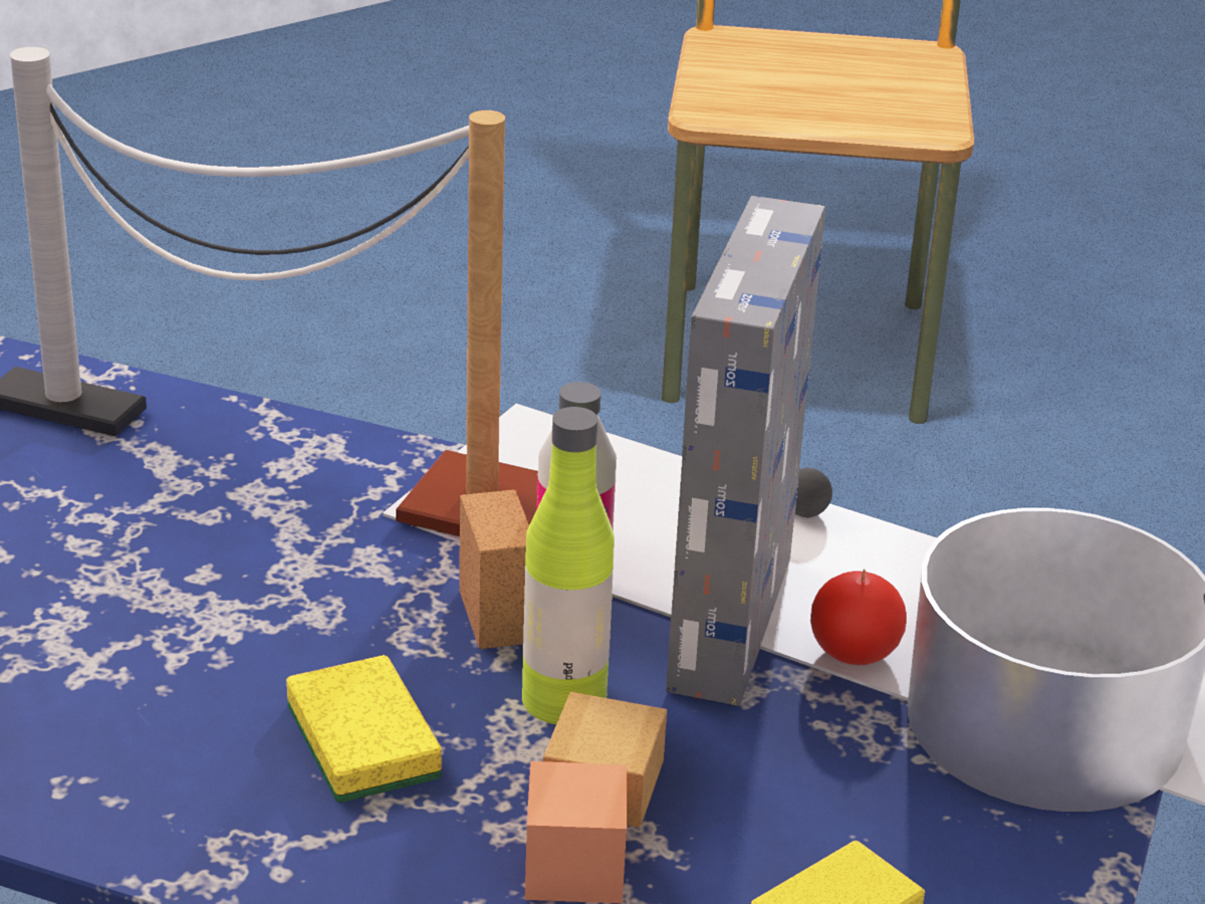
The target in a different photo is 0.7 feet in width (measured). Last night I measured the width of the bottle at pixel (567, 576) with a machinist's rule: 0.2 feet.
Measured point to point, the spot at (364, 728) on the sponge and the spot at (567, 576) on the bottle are 0.6 feet apart.
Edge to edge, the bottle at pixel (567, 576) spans 0.2 feet.
